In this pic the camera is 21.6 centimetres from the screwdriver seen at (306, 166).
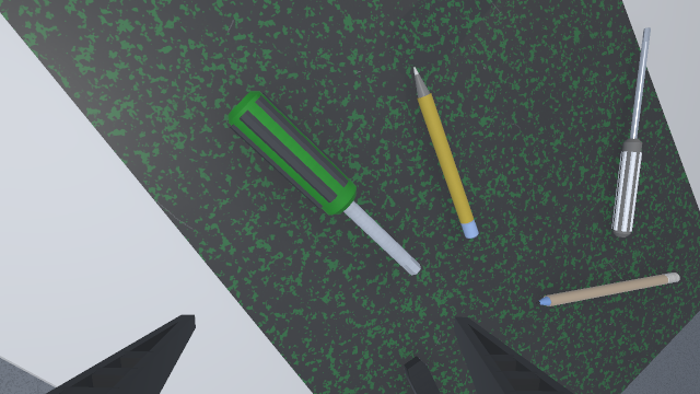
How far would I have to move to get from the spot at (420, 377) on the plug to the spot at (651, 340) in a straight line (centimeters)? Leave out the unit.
22.4
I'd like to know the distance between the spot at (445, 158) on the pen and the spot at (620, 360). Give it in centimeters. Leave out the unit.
24.2
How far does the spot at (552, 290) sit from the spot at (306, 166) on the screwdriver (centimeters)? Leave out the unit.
21.5
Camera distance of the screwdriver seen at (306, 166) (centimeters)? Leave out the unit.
21.6
